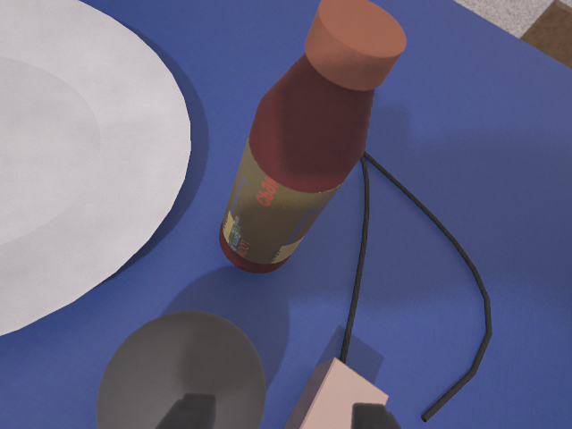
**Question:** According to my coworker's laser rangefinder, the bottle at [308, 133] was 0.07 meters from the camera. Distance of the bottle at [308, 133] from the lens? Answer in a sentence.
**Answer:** The distance from the camera to the bottle at [308, 133] is 0.07 meters.

